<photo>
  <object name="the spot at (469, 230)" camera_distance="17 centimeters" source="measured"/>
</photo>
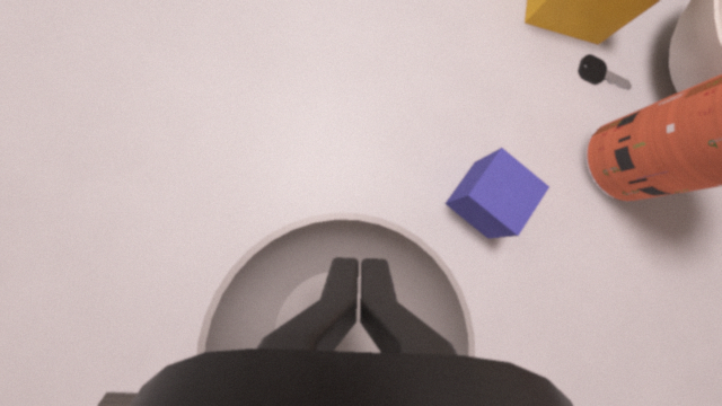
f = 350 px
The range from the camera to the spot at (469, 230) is 17 centimeters.
